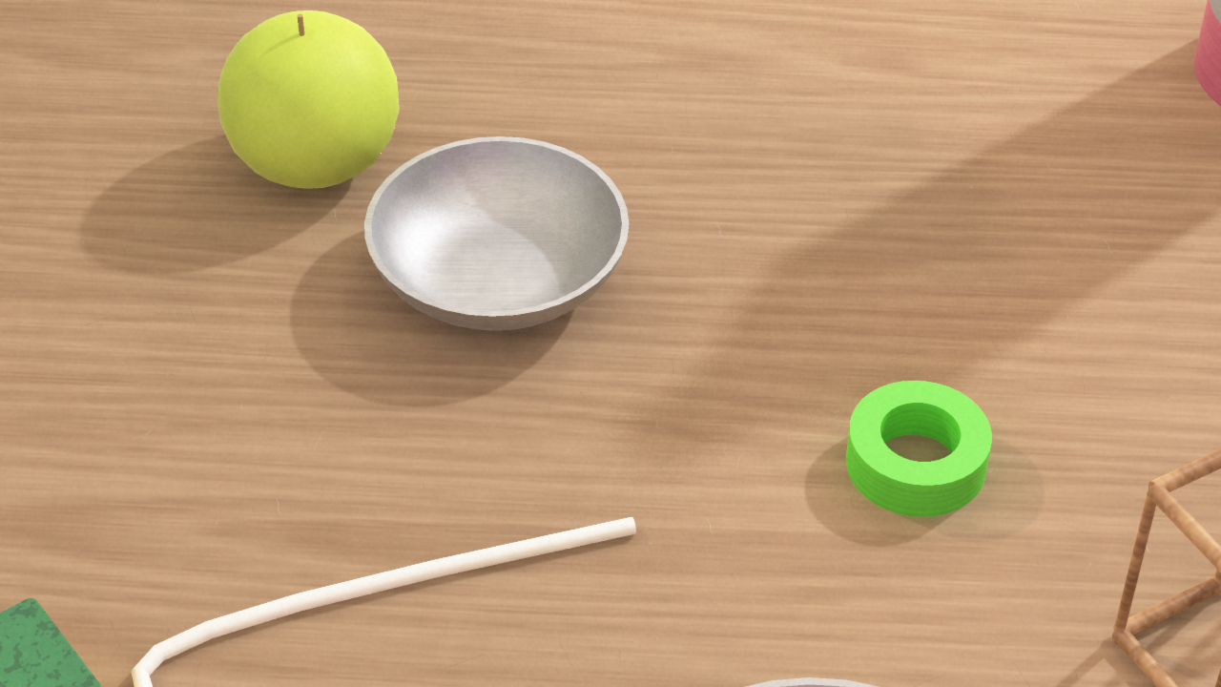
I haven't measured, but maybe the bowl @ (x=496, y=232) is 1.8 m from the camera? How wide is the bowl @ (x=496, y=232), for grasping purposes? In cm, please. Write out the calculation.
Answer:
Depth ≈ 104.8 cm
Edges: (364, 233), (627, 233)
Size in the image = 627 - 364 = 263 px
Focal length ≈ 2480 px
True size = depth × size in the image / focal length = 104.8 × 263 / 2480 = 11.1 cm
